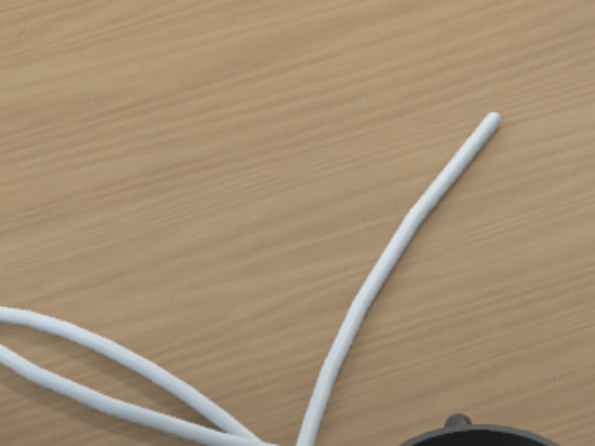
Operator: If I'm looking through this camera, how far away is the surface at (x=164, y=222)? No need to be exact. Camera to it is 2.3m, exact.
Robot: No need to estimate: it's 2.3m.
